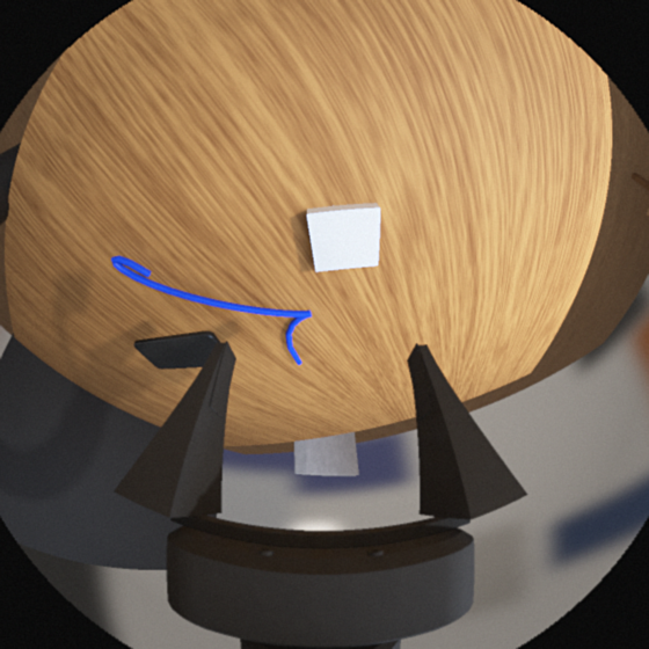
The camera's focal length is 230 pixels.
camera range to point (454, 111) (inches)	3.6
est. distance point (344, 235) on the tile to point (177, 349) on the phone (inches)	9.5
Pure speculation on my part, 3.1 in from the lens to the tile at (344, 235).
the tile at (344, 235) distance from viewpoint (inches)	6.2
